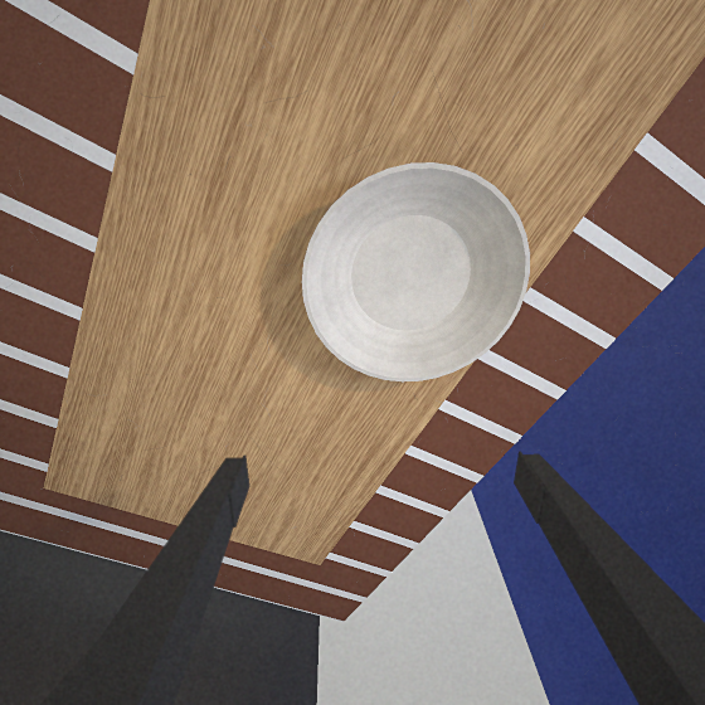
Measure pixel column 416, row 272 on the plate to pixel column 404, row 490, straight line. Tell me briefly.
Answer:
roughly 22.1cm
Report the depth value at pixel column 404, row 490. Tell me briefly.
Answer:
Depth: 40cm.
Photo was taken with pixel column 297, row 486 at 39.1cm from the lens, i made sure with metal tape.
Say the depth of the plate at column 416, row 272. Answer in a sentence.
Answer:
That's 28.7cm.
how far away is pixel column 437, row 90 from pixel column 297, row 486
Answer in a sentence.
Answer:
It comes to 33.5cm.
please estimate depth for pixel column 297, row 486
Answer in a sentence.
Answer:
The answer is 39.1cm.
